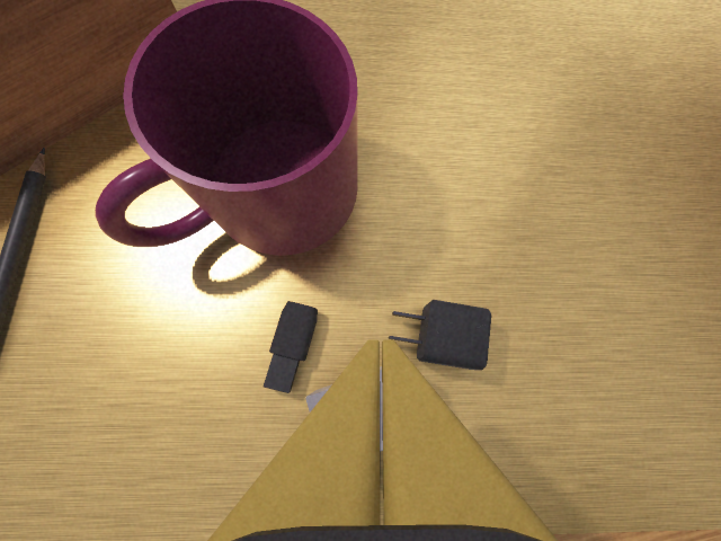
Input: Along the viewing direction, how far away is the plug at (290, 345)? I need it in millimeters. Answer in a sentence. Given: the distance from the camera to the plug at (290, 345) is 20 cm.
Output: Along the camera's viewing axis, the plug at (290, 345) is 200 mm out.
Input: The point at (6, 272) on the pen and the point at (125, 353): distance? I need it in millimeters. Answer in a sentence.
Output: As the crow flies, the point at (6, 272) on the pen to the point at (125, 353) is 76 mm.
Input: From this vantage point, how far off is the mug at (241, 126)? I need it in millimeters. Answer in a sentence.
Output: The distance between the lens and the mug at (241, 126) is 236 mm.
